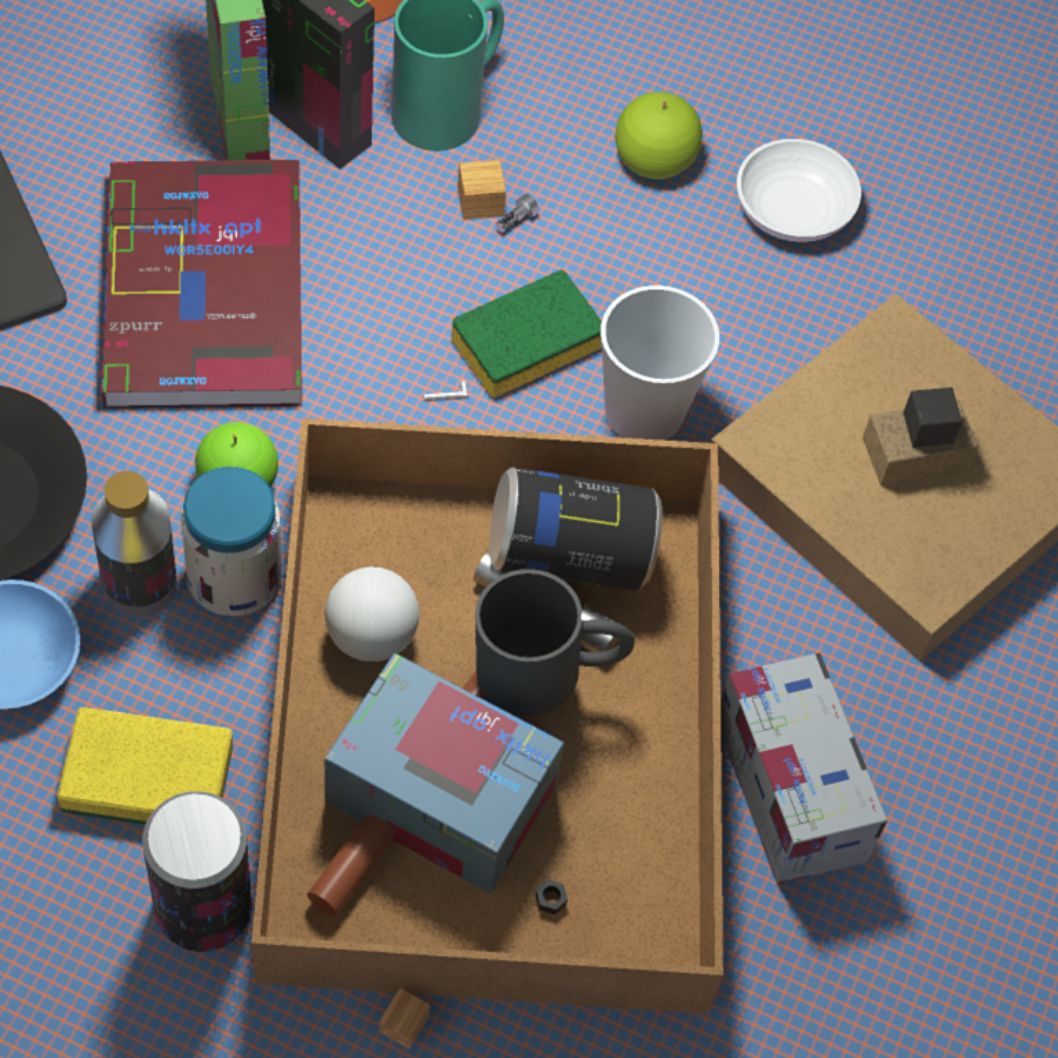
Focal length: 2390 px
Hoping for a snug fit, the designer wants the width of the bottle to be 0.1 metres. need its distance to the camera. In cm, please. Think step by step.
Physical span ~ 5.3 cm
Edge pixels: (95, 550), (171, 537)
Span in pixels = sqrt((171 - 95)**2 + (550 - 537)**2) = 77 px
Depth = focal length * physical span / span in pixels = 2390 * 5.3 / 77 = 164.5 cm
